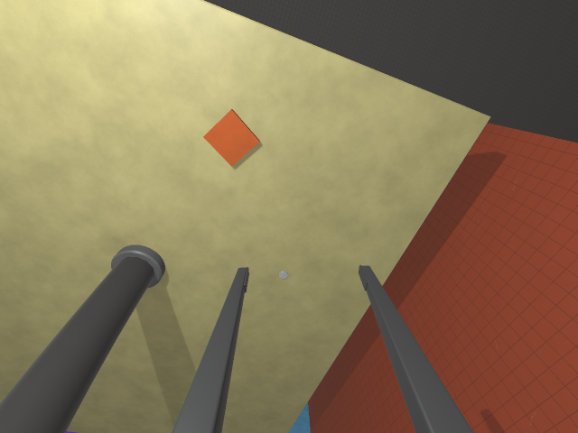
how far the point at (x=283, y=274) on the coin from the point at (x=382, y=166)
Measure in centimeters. 27.2 centimetres
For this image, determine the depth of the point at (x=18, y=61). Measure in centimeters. 35 centimetres
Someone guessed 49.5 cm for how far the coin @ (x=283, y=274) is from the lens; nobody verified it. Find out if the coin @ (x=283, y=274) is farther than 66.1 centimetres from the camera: no
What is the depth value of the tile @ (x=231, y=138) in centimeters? 39.6 centimetres
